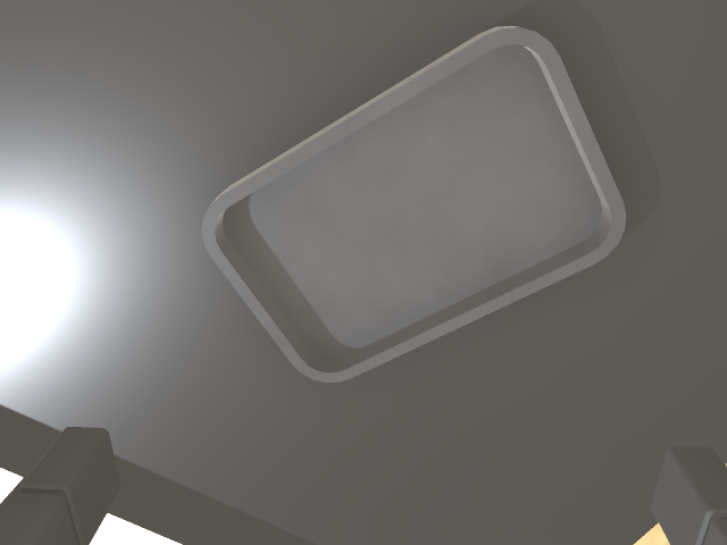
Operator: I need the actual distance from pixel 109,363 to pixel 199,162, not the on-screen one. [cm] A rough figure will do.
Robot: 16 centimetres.
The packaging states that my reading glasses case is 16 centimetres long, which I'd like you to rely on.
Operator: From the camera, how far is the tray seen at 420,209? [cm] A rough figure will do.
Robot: 32 centimetres.
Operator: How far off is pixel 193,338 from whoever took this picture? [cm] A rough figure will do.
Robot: 37 centimetres.
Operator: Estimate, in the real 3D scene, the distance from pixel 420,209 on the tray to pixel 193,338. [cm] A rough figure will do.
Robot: 17 centimetres.
